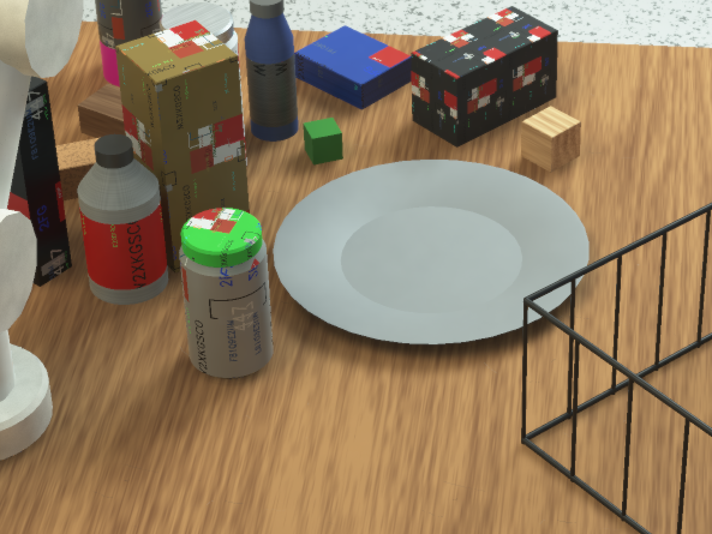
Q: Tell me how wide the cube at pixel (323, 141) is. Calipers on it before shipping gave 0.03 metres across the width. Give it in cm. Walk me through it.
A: Actual size ≈ 3.0 cm (from the question)
No estimate is needed, so the answer is 3.0 cm.
